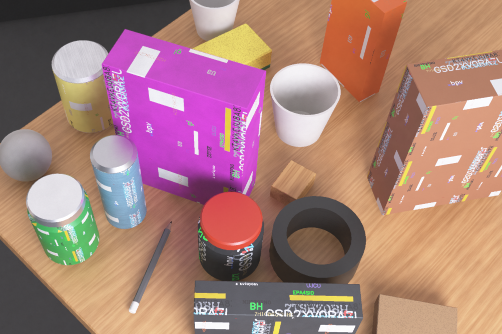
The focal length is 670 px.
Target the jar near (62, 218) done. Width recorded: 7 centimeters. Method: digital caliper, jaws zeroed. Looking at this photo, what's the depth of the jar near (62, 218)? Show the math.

Real size = 7.0 cm (as stated)
Edges: (35, 231), (90, 206)
Size in the image = √((90 - 35)² + (231 - 206)²) = 60 px
Depth = focal length × real size / size in the image = 670 × 7.0 / 60 = 78.2 cm
